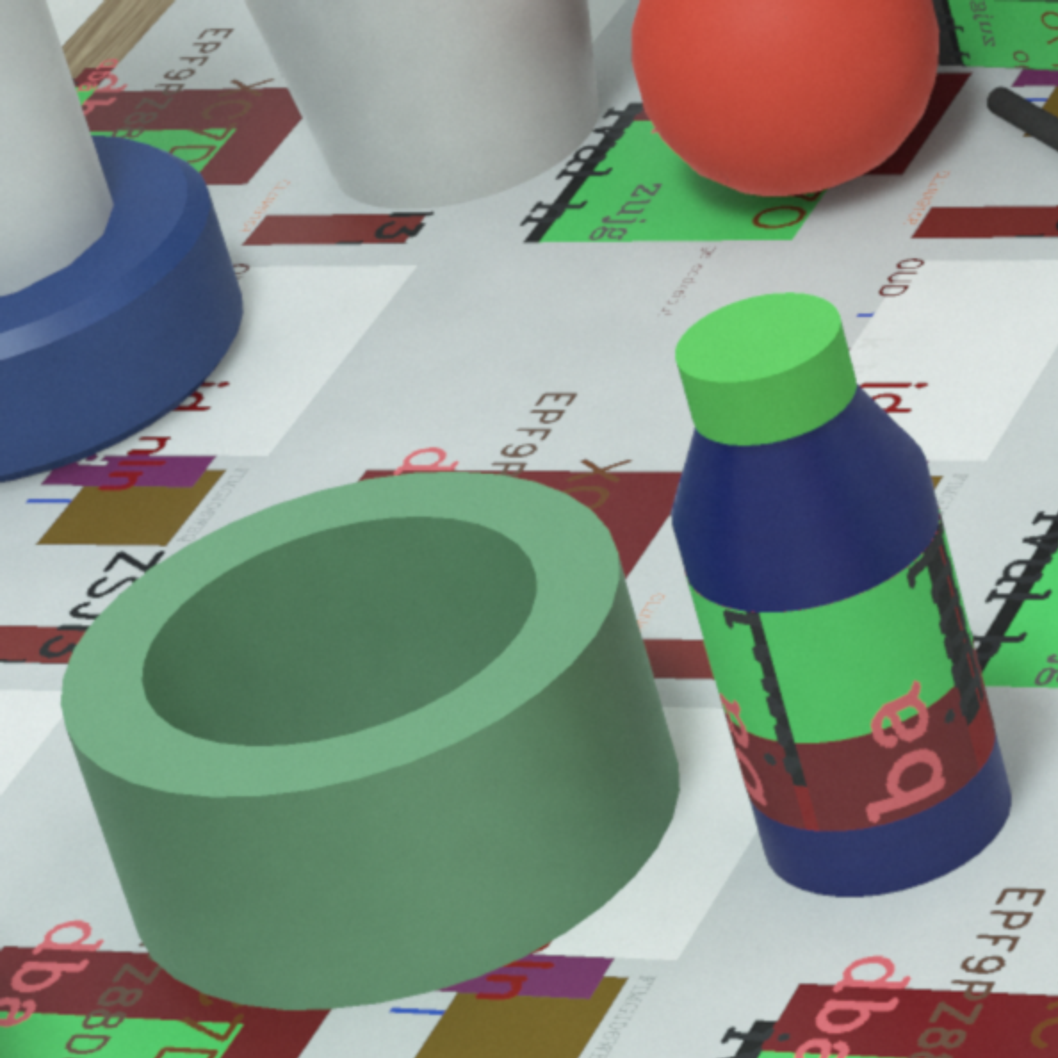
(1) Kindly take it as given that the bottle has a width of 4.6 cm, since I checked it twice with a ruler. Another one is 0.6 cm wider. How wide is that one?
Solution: 5.2 cm
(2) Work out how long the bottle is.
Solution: Around 11.1 cm
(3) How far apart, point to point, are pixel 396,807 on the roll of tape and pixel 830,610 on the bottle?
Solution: Around 8.7 cm
